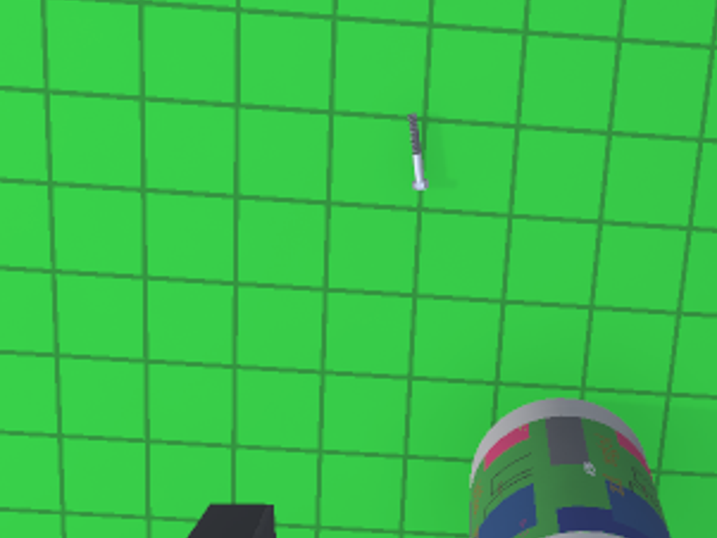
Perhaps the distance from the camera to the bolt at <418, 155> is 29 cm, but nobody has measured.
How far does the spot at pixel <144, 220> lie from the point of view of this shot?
36.9 cm

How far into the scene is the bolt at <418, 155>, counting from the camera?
34.9 cm

